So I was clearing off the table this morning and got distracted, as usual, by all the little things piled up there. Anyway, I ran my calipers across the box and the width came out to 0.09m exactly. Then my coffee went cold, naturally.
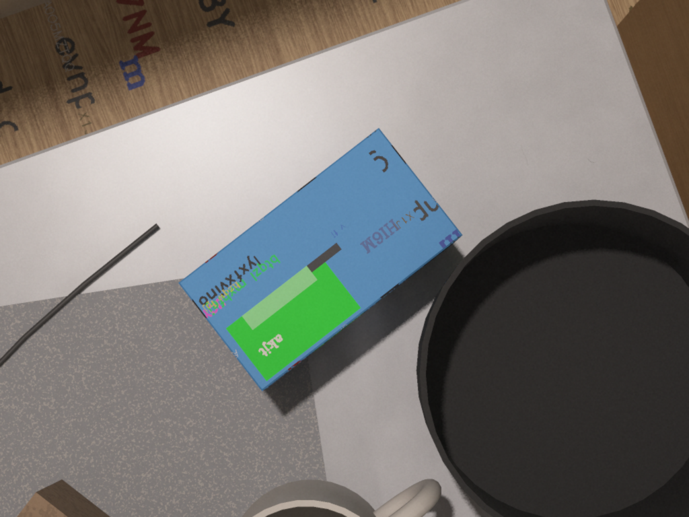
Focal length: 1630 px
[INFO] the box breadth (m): 0.09
